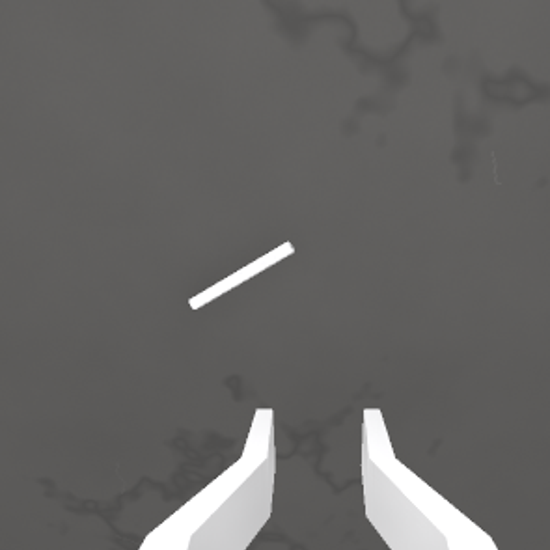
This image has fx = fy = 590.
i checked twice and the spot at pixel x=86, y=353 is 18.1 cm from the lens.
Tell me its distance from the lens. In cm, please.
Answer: 18.1 cm
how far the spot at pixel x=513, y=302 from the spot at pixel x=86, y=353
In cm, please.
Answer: about 12.8 cm
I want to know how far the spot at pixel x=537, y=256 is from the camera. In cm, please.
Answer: about 16 cm
